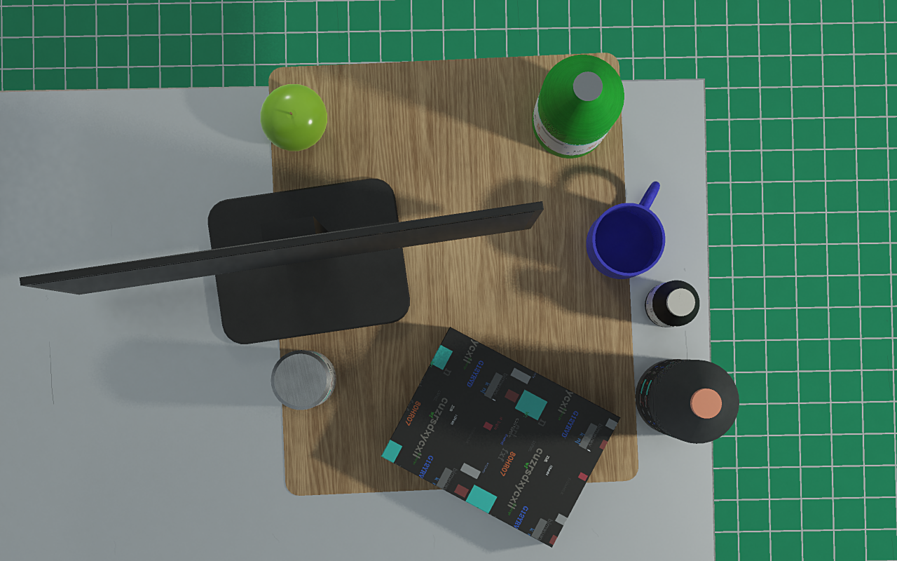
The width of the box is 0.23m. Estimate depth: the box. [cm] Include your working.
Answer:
True size = 23.0 cm (your figure)
Edge pixels: (416, 391), (586, 482)
Size in the image = sqrt((586 - 416)^2 + (482 - 391)^2) = 193 px
Focal length ≈ 2050 px
Depth = focal length * true size / size in the image = 2050 * 23.0 / 193 = 244.3 cm
